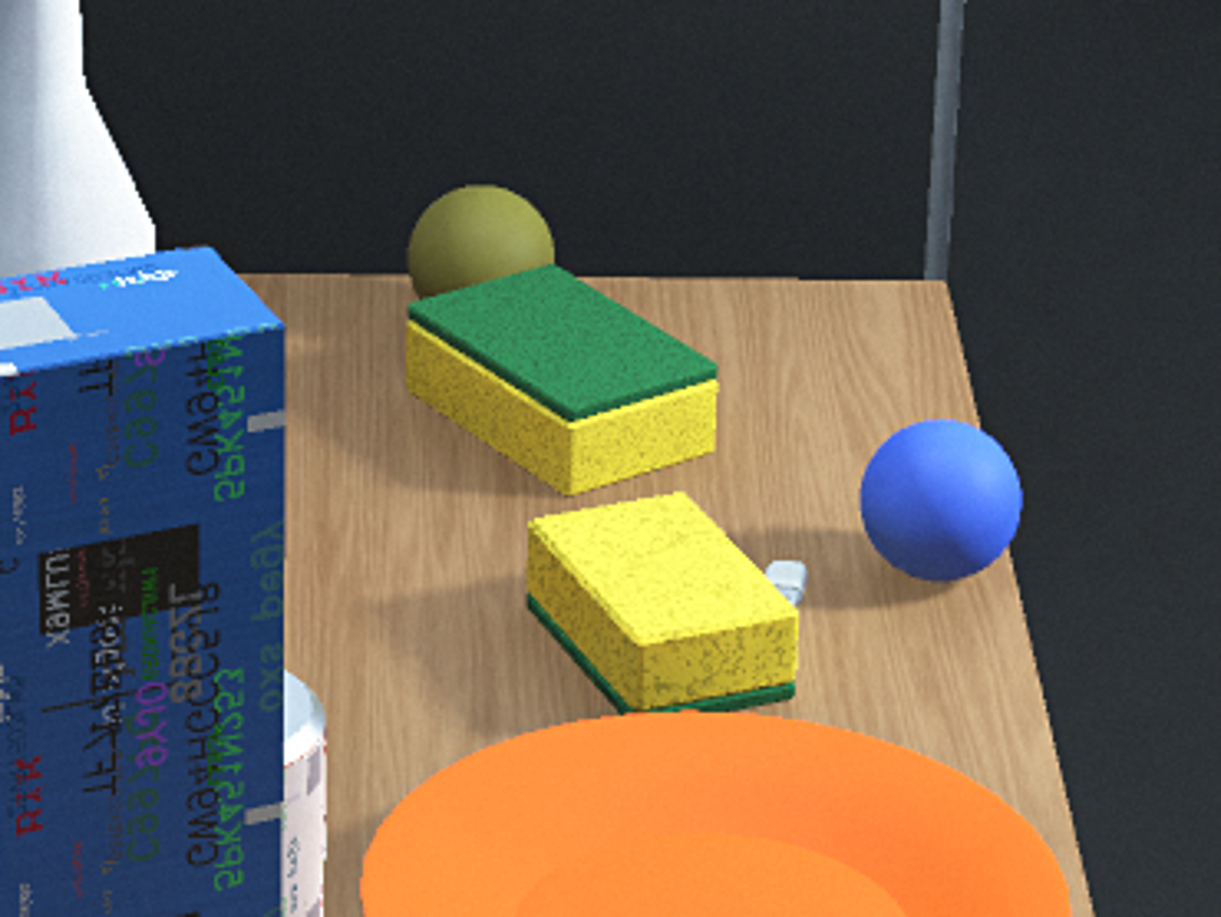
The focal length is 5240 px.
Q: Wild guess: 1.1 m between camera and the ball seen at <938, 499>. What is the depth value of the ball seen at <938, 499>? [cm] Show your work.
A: Real size: about 5.5 cm
Edge pixels: (882, 443), (994, 555)
Size in the image = sqrt((994 - 882)^2 + (555 - 443)^2) = 158 px
Depth = focal length * real size / size in the image = 5240 * 5.5 / 158 = 182.4 cm
